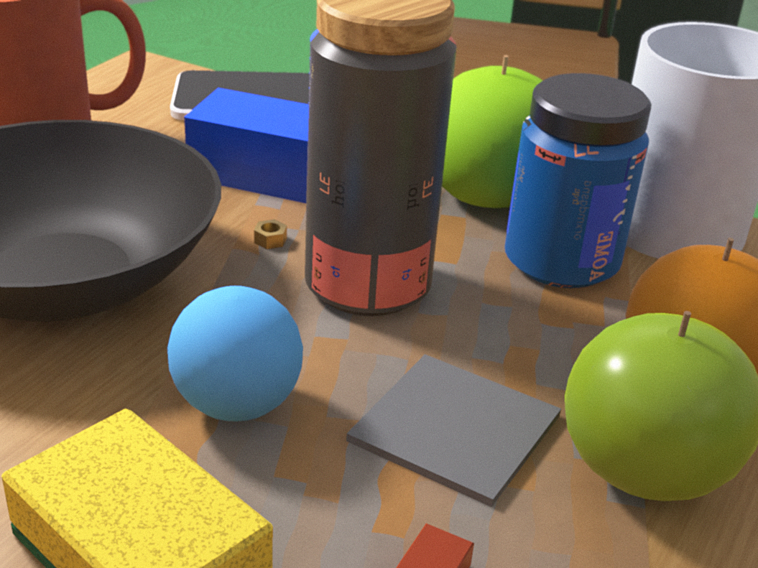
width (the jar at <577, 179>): 6 centimetres
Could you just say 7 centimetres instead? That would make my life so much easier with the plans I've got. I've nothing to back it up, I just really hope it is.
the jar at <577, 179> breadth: 6 centimetres
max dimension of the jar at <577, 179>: 11 centimetres
